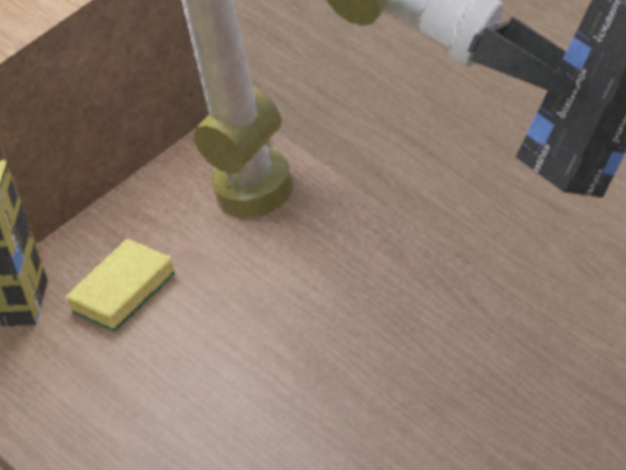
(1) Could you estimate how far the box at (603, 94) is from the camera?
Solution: The depth of the box at (603, 94) is 2.8m.
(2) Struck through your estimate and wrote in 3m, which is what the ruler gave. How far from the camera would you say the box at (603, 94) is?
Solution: The camera depth at the box at (603, 94) is 3m.
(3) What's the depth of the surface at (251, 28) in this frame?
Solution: The range from the camera to the surface at (251, 28) is 5.2m.
